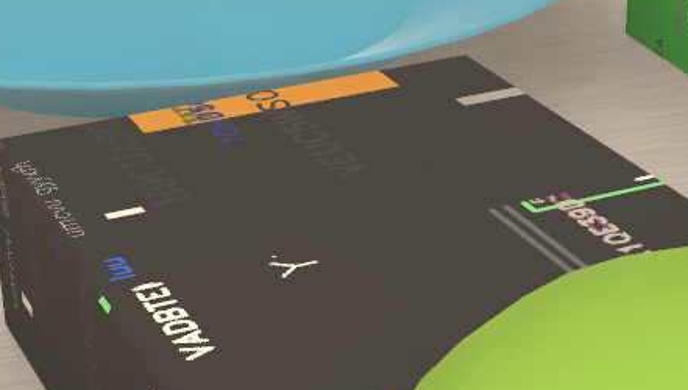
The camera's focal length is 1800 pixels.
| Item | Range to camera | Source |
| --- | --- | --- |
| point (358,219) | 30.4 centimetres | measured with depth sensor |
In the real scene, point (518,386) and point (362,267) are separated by 11.2 centimetres, point to point.
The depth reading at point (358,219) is 30.4 centimetres.
